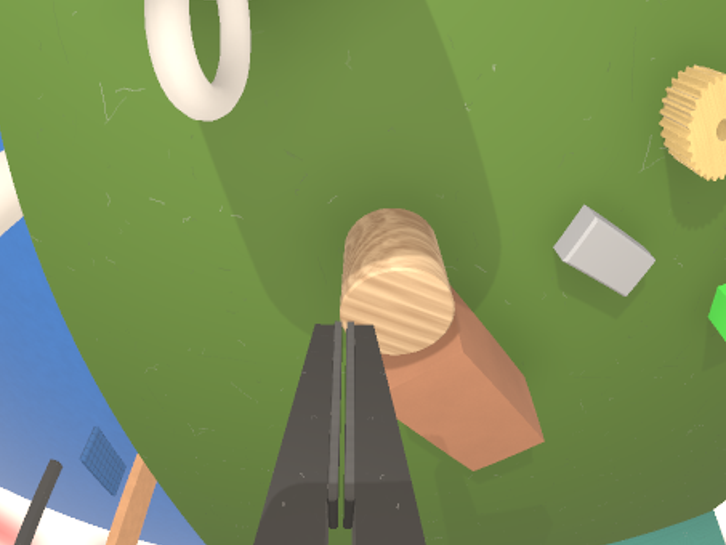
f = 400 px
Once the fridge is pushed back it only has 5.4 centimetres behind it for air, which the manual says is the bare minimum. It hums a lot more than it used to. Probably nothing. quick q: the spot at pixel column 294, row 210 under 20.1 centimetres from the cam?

yes

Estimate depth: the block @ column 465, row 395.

17.1 centimetres

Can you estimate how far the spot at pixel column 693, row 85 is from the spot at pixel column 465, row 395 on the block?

17.4 centimetres

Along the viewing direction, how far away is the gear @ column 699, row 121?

12 centimetres

